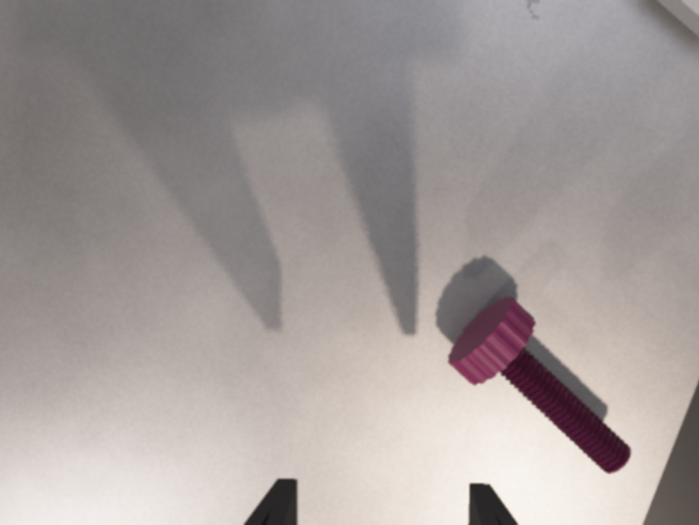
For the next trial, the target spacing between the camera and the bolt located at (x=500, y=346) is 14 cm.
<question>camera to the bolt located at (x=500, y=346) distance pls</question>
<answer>Approx. 12 cm.</answer>
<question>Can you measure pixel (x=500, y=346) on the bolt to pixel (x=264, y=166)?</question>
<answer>Approx. 6.4 cm.</answer>
